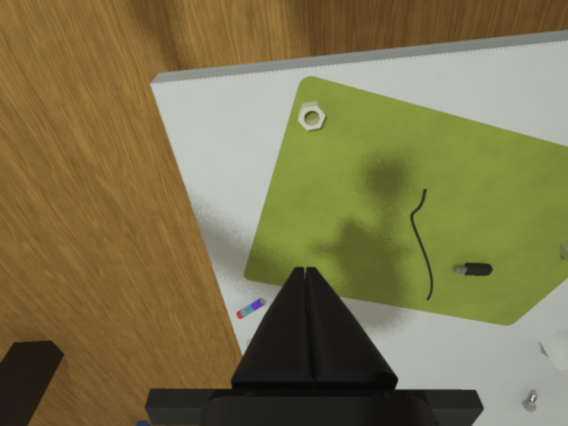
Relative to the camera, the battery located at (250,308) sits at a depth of 45.1 cm.
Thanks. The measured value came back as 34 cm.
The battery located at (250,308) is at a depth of 34 cm.
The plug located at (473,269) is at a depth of 30.1 cm.
